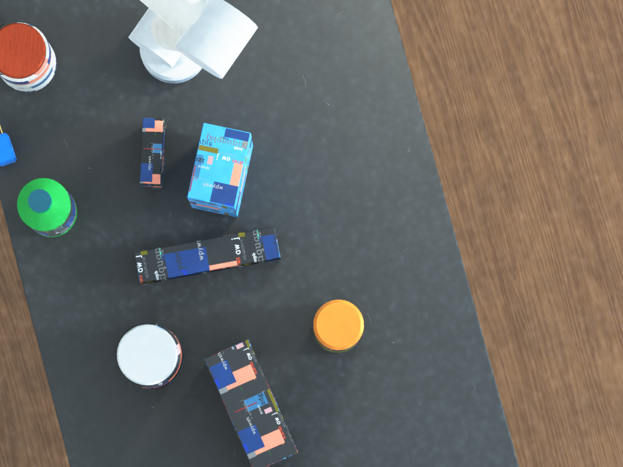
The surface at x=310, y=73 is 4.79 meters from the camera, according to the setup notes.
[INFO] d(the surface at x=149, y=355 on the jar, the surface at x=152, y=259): 0.2 meters.
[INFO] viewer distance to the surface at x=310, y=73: 4.79 meters.
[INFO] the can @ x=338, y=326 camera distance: 4.59 meters.
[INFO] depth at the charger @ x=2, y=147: 4.73 meters.
